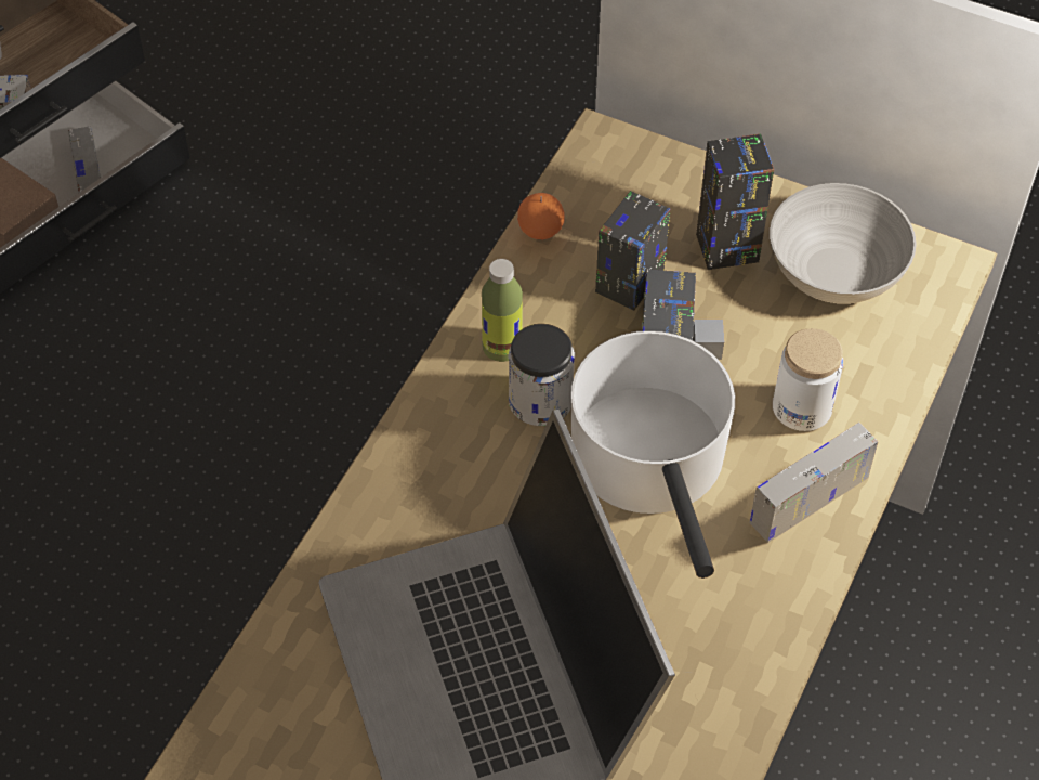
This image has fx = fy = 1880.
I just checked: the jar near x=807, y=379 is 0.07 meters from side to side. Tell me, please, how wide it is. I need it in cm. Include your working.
Physical size ≈ 7.0 cm (from the question)
No estimate is needed, so the answer is 7.0 cm.
